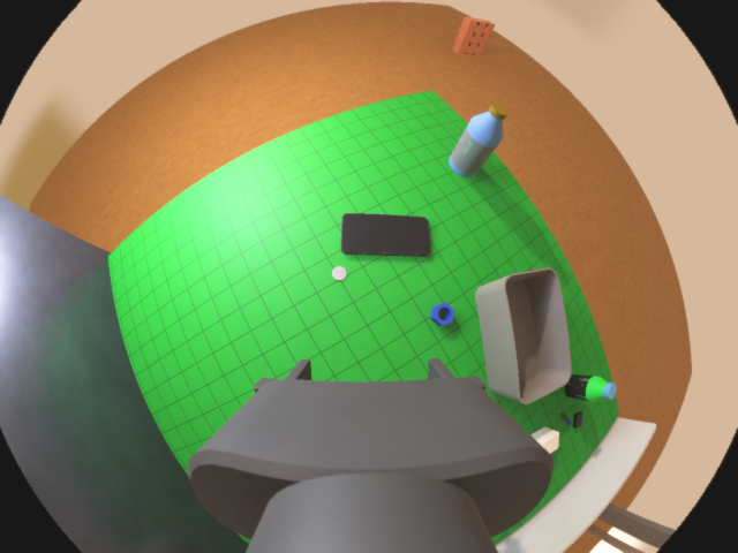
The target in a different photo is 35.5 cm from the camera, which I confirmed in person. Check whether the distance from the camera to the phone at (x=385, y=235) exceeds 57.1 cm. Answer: no
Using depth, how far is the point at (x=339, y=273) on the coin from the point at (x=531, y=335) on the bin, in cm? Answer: 36.4 cm
